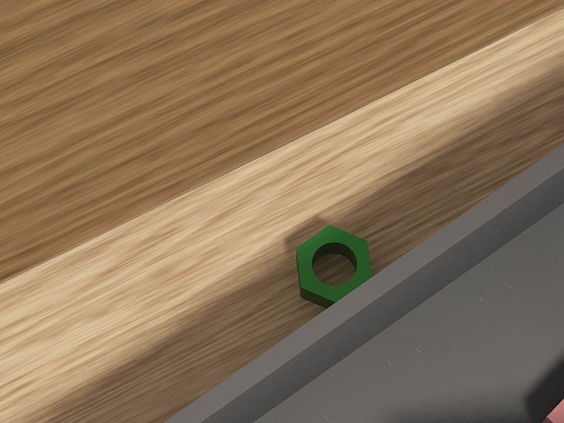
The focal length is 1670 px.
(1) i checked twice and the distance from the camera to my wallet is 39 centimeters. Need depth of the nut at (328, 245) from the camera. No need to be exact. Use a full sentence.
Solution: Along the camera's viewing axis, the nut at (328, 245) is 75 centimeters out.
